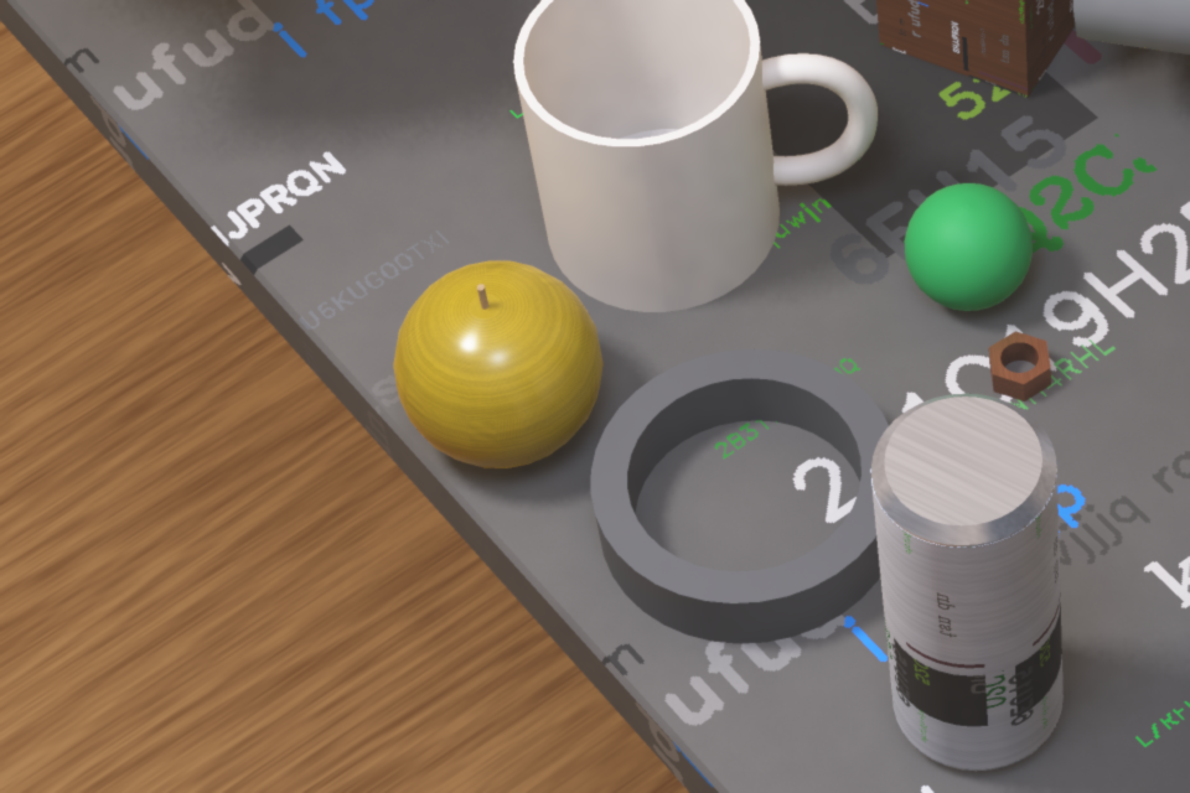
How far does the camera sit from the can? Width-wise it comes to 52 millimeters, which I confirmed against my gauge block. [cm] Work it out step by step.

True size ≈ 5.2 cm (your figure)
Opposite edges: (882, 585), (1059, 578)
Size in pixels = sqrt((1059 - 882)^2 + (585 - 578)^2) = 177 px
Focal length ≈ 3760 px
Depth = focal length * true size / size in pixels = 3760 * 5.2 / 177 = 110.5 cm
